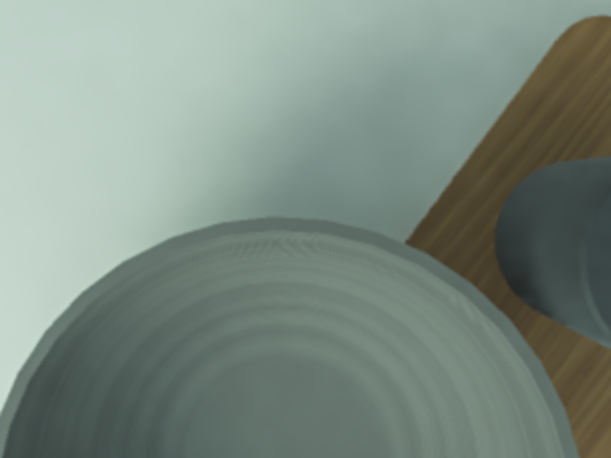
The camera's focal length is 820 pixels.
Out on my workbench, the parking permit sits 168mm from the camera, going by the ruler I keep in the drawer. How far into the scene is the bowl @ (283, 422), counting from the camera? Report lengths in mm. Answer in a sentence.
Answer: The camera is 219mm from the bowl @ (283, 422).
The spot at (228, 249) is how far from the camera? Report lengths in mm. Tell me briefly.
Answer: Roughly 189mm.
